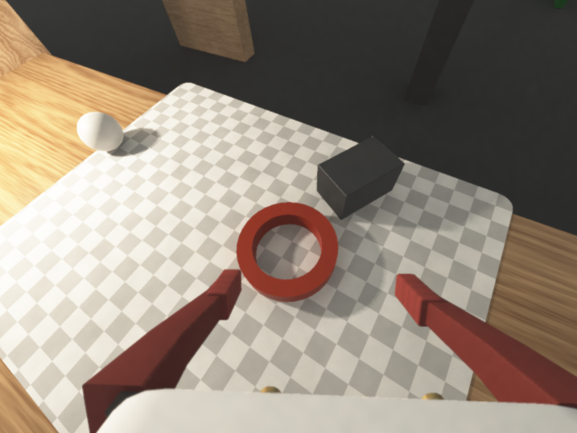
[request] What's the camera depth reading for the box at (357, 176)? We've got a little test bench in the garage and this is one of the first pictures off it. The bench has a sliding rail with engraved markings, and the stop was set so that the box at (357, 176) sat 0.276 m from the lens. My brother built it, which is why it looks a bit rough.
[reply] 0.276 m
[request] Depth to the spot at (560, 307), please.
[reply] 0.246 m
